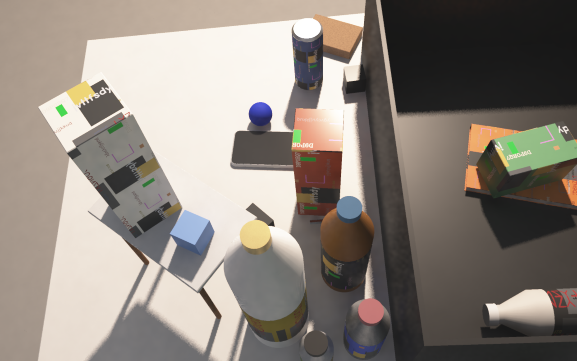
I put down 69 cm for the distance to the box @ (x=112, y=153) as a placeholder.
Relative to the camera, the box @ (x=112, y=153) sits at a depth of 51.1 cm.
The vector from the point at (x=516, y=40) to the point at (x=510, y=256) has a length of 43.3 cm.
